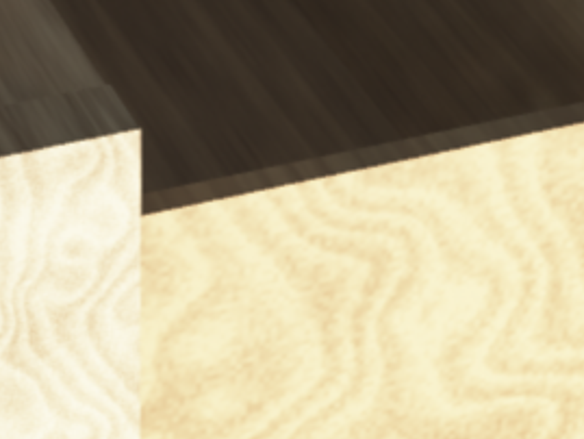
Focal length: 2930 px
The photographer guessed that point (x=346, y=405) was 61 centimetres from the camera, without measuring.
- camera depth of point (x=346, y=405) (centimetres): 69
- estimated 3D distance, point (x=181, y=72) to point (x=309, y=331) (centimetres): 20
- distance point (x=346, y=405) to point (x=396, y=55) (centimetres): 16
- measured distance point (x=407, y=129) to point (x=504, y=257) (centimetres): 15
